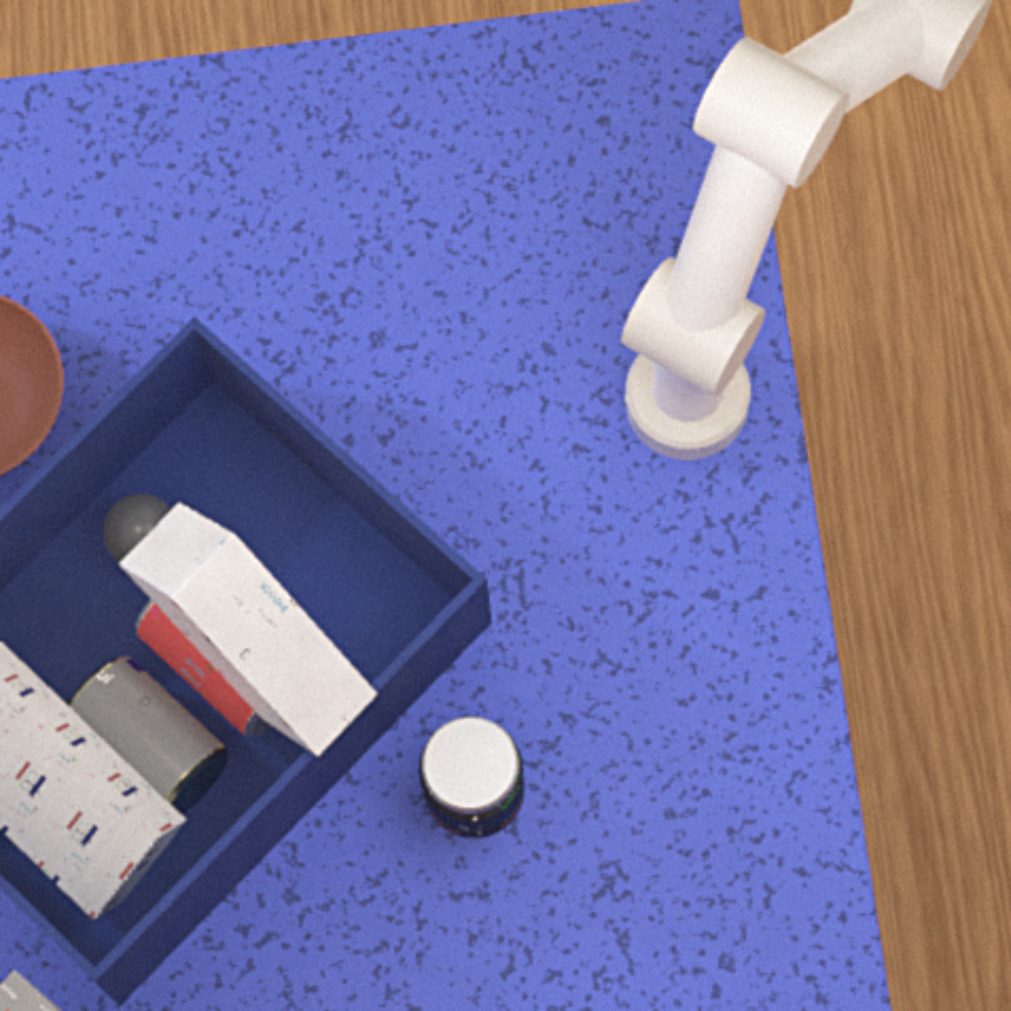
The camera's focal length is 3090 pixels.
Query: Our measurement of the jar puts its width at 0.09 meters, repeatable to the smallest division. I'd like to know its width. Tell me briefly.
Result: I'll go with the given 0.09 meters.
